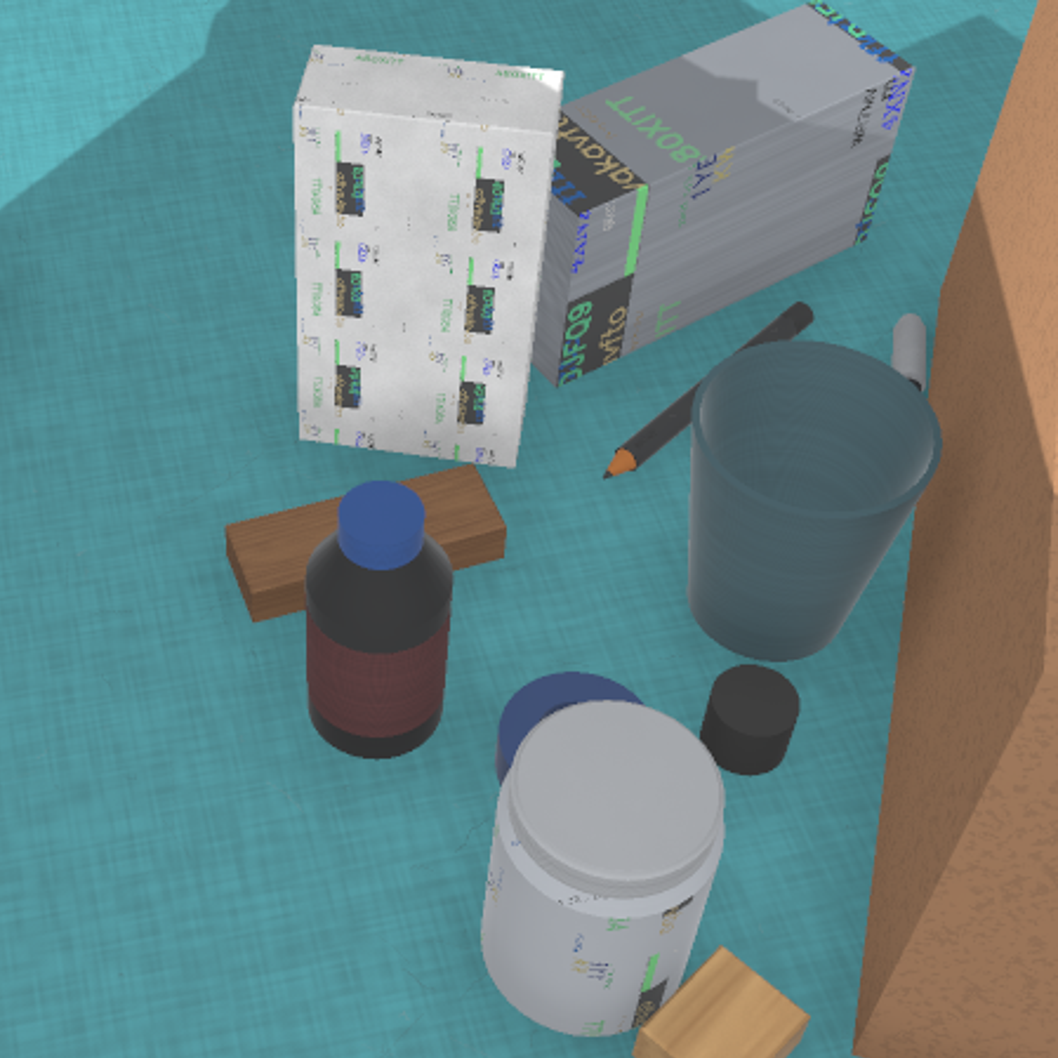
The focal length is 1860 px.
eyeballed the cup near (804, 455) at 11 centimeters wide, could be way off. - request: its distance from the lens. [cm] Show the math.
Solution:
Actual size ≈ 8.3 cm
Edge pixels: (690, 436), (884, 553)
Size in the image = √((884 − 690)² + (553 − 436)²) = 227 px
Depth = focal length × actual size / size in the image = 1860 × 8.3 / 227 = 68.0 cm
